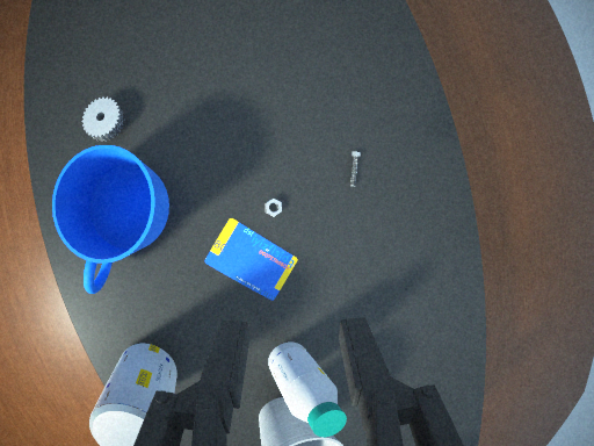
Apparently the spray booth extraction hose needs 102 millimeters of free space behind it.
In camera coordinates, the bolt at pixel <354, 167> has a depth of 327 millimeters.
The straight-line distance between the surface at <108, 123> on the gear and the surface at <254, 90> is 160 millimeters.
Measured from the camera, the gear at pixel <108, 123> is 234 millimeters away.
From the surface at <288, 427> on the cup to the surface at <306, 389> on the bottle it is 70 millimeters.
